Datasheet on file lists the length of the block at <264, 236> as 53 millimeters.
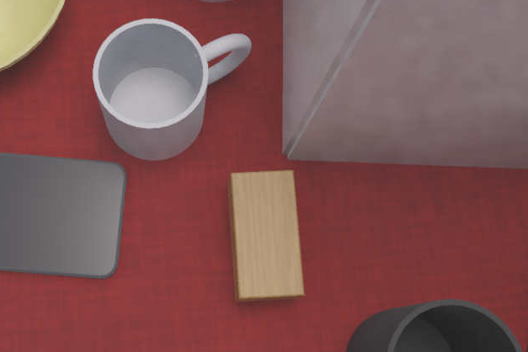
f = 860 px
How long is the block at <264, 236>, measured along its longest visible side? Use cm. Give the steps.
Physical span = 5.3 cm (from the question)
No estimate is needed, so the answer is 5.3 cm.
